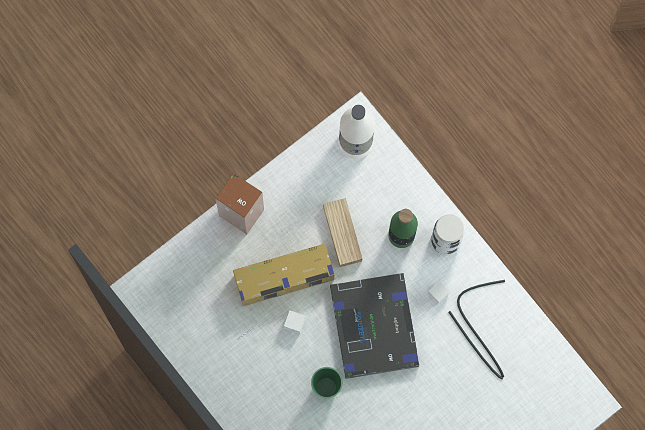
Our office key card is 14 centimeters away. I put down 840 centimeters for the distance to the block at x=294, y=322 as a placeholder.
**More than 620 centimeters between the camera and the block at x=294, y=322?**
No.

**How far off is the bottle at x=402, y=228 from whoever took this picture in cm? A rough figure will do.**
Approx. 510 centimeters.

